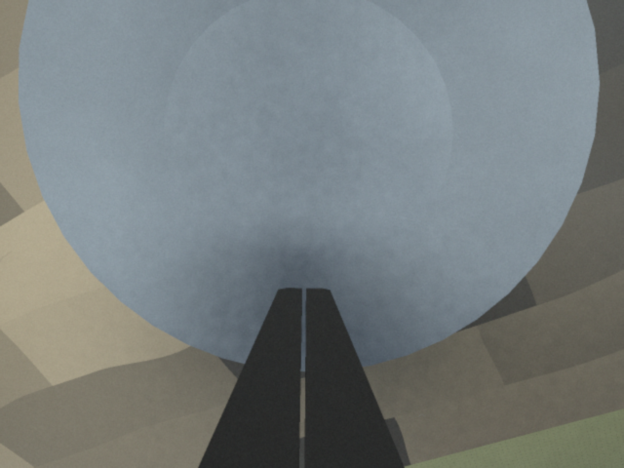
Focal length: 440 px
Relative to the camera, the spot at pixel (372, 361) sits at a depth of 186 millimeters.
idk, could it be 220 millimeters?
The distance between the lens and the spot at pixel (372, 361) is 186 millimeters.
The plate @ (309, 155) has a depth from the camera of 161 millimeters.
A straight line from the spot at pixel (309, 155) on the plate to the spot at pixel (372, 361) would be 91 millimeters long.
